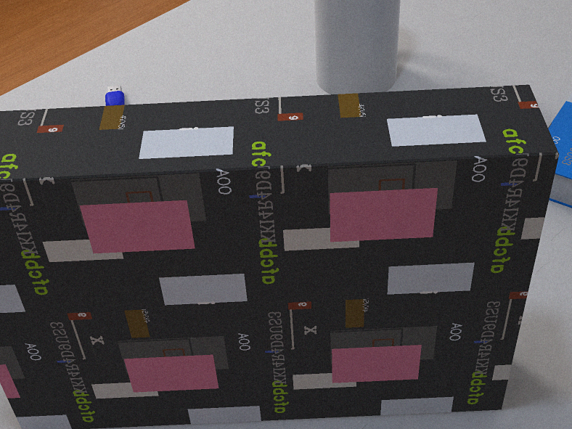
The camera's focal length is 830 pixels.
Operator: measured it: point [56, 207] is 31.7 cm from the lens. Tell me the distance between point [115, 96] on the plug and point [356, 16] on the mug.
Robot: 19.2 cm
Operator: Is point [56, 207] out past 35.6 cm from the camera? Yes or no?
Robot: no
